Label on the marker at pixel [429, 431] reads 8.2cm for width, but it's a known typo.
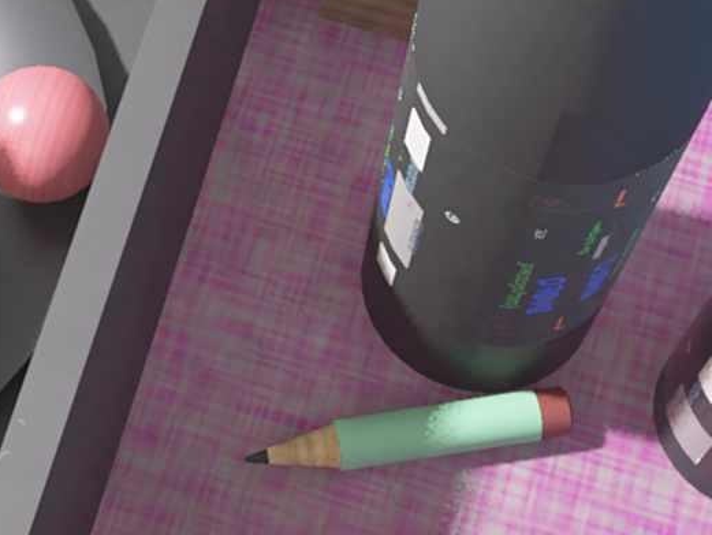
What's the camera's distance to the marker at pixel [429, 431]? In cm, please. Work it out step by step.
True size ≈ 1.5 cm
Endpoints: (404, 409), (412, 459)
Size in the image = √((412 − 404)² + (459 − 409)²) = 51 px
Focal length ≈ 1910 px
Distance = focal length × true size ÷ size in the image = 1910 × 1.5 ÷ 51 = 56.2 cm
